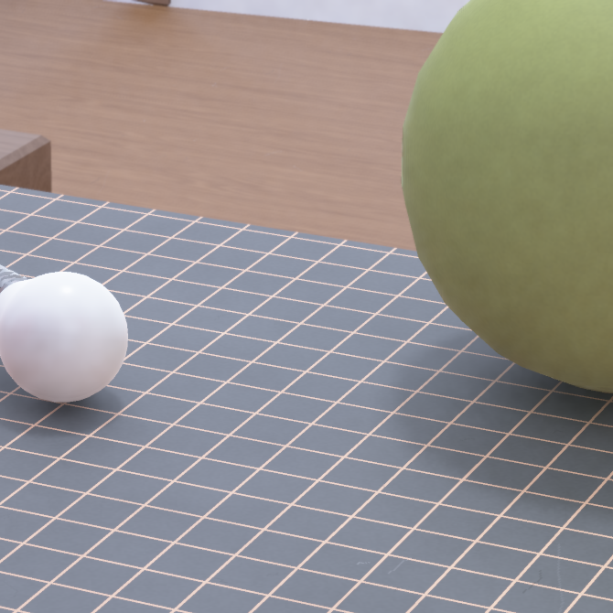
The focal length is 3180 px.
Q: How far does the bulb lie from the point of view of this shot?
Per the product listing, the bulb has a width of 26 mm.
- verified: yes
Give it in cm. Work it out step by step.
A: Physical size = 2.6 cm (given)
Endpoints: (1, 357), (98, 283)
Size in the image = √((98 - 1)² + (357 - 283)²) = 122 px
Distance = focal length × physical size / size in the image = 3180 × 2.6 / 122 = 67.8 cm
